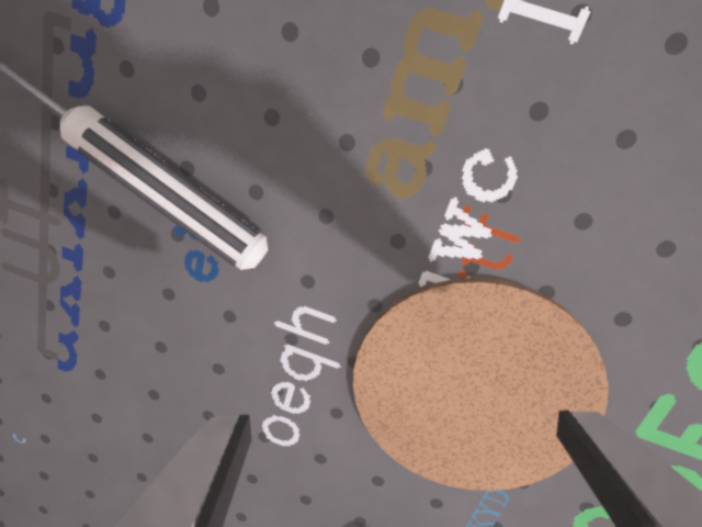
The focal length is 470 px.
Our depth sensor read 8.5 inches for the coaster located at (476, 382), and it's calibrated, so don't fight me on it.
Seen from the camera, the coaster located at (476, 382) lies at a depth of 8.5 inches.
